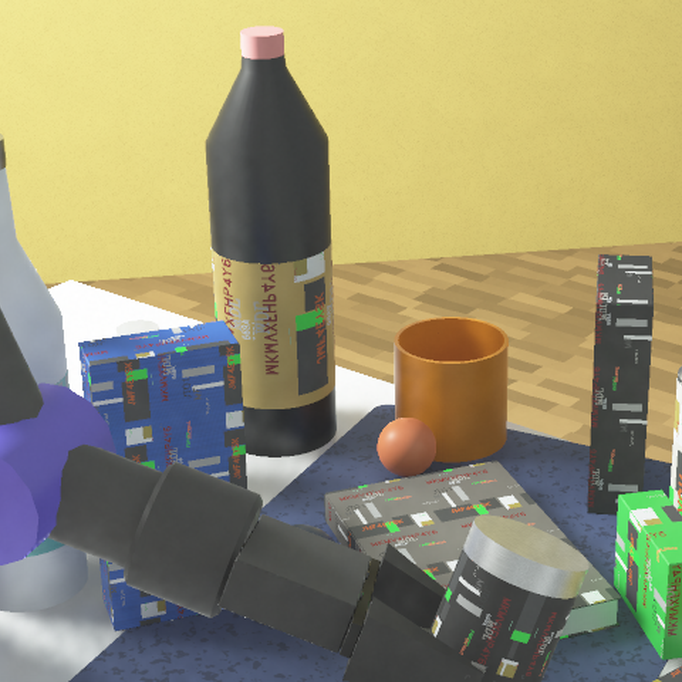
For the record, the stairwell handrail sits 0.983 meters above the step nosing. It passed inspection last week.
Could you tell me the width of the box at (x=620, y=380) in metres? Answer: It's about 0.037 meters across.
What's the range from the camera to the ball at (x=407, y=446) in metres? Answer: That's 1.173 meters.
